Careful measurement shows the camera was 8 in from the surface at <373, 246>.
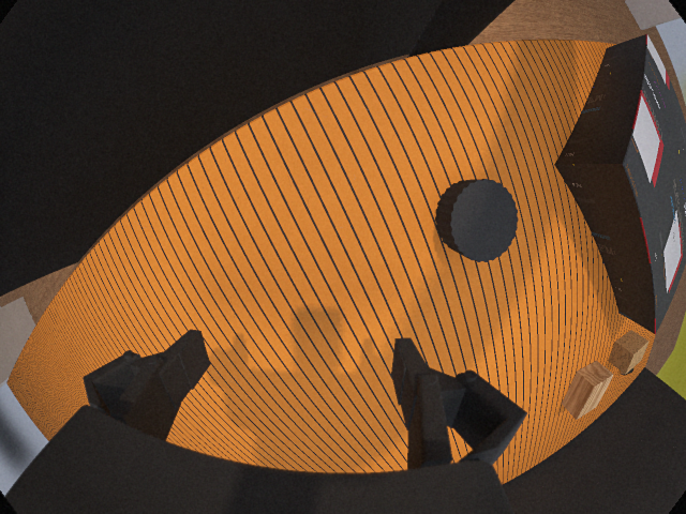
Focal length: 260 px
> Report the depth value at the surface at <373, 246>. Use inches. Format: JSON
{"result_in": 8}
